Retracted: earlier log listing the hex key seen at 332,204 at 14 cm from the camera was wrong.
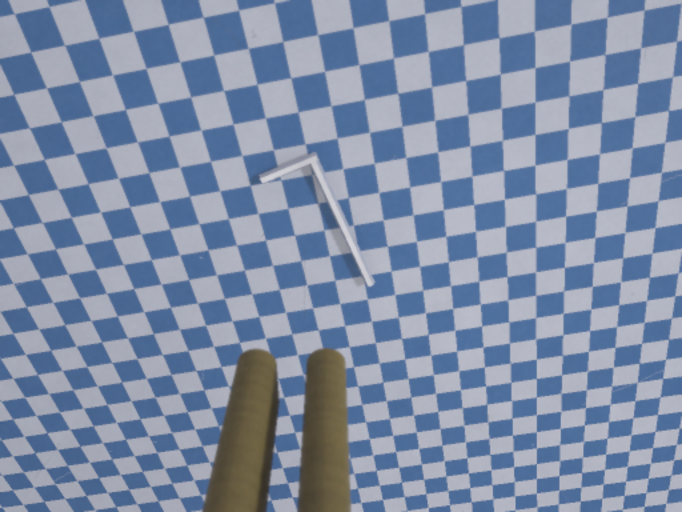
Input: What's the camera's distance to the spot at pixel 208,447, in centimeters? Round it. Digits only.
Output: 25
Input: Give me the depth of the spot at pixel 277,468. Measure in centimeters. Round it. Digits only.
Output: 26
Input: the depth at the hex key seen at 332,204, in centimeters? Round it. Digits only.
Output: 19
